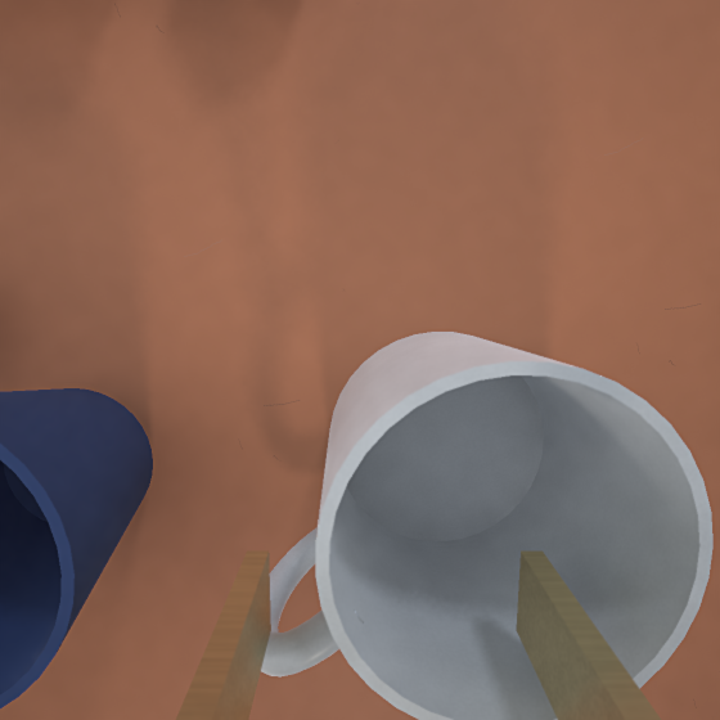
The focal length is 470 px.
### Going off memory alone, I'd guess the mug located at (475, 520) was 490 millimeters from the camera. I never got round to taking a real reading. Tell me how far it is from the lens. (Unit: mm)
192 millimeters

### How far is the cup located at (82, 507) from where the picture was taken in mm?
122 millimeters

